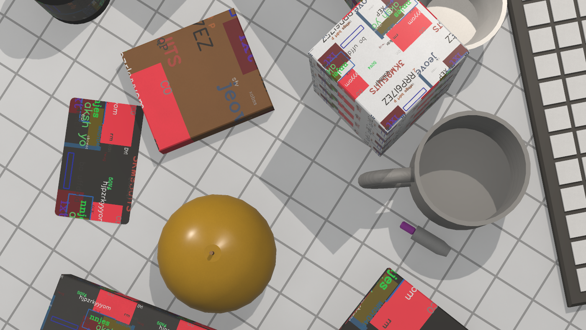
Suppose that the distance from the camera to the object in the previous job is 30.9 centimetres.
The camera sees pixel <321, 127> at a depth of 112 centimetres.
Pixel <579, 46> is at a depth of 110.4 centimetres.
